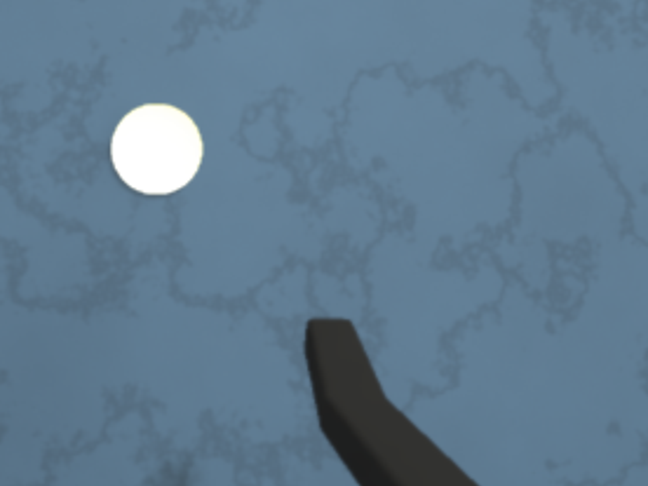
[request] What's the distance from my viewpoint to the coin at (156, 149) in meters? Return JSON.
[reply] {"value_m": 0.205}
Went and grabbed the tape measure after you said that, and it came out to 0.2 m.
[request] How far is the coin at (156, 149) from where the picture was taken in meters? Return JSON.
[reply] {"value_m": 0.2}
